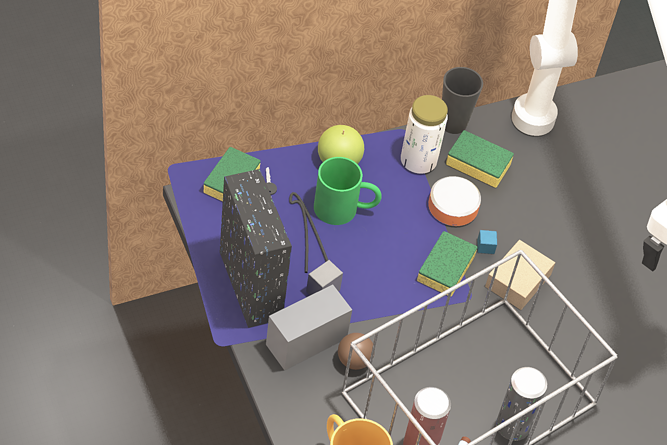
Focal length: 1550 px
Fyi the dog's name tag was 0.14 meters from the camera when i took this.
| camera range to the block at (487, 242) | 2.54 meters |
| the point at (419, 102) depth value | 2.56 meters |
